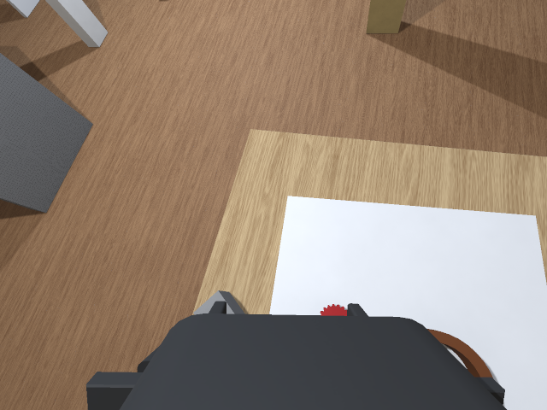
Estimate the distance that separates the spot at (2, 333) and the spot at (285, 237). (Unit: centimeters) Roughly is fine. approx 144 centimeters
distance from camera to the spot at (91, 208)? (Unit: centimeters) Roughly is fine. Roughly 123 centimeters.
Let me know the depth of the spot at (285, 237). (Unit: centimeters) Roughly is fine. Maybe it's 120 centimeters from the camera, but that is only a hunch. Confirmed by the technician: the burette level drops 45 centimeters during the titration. Looks like 35 centimeters.
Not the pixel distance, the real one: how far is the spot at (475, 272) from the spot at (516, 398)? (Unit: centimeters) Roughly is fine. Looks like 12 centimeters.
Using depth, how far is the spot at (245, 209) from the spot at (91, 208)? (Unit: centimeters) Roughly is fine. About 118 centimeters apart.
